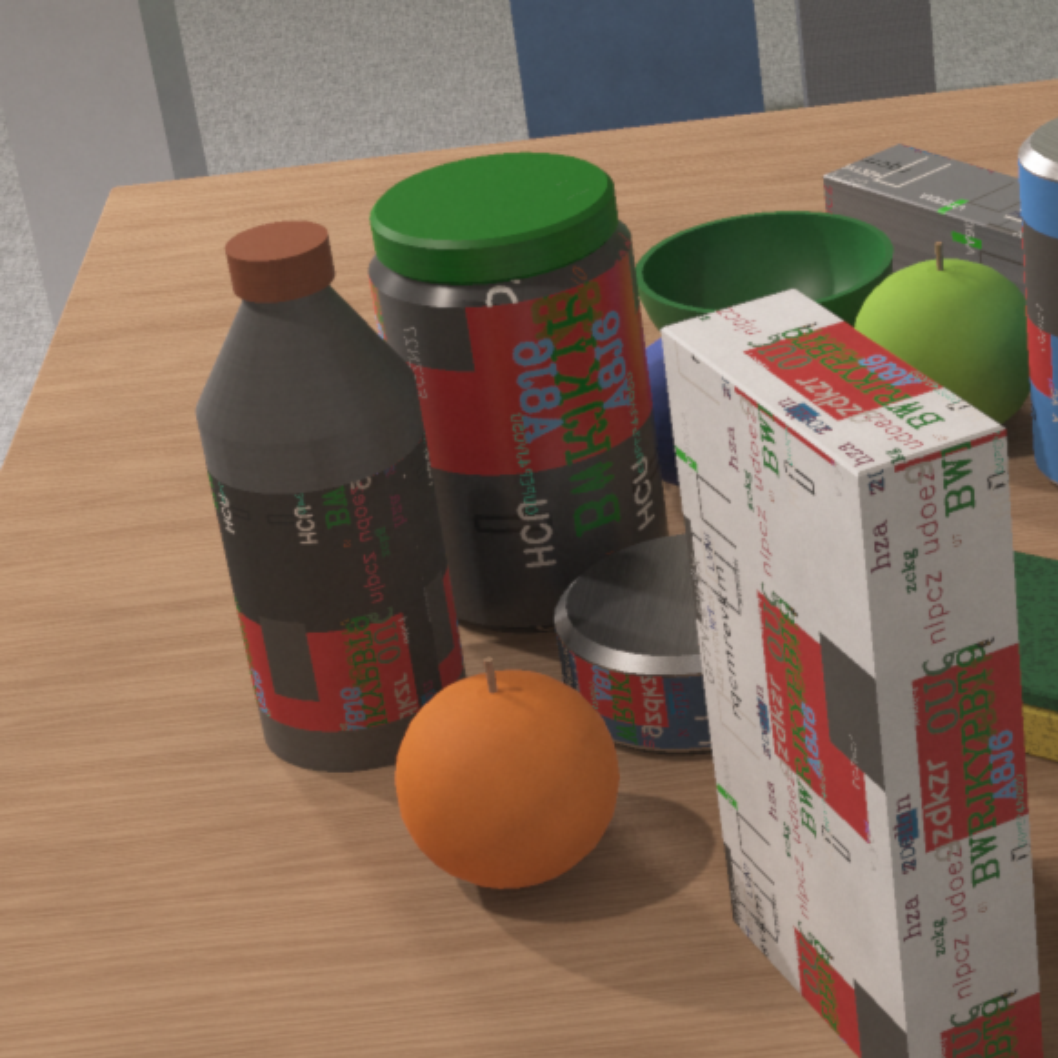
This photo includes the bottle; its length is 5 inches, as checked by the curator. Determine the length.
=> 5 inches
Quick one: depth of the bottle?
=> ~24.1 inches
